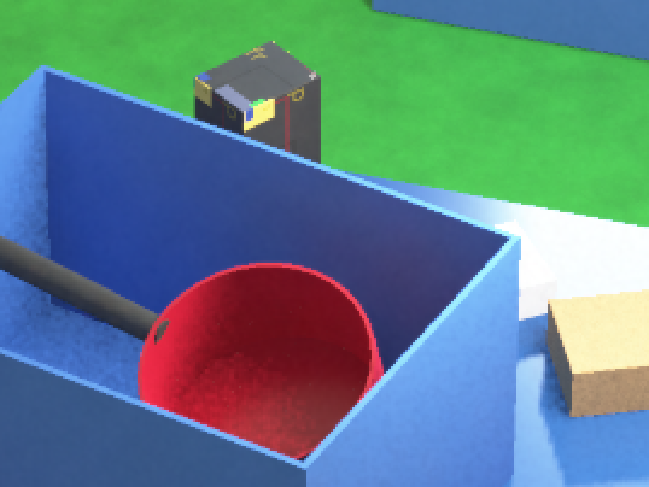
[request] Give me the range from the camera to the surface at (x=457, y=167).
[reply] 6.22 metres
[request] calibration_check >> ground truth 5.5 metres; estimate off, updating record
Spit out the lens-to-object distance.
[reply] 5.5 metres
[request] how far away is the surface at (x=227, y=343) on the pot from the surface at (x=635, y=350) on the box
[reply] 0.28 metres
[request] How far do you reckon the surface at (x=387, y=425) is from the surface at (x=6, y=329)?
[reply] 0.39 metres
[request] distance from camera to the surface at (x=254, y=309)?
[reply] 4.04 metres
